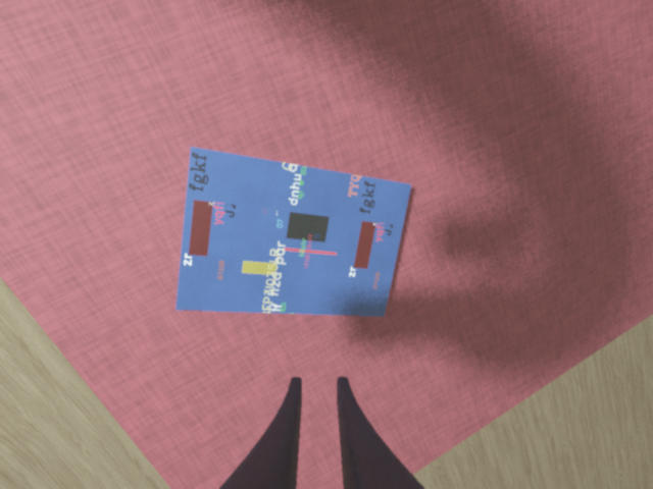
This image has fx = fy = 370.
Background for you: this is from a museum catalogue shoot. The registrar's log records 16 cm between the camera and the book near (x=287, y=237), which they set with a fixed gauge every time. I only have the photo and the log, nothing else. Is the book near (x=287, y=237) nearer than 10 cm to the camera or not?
No
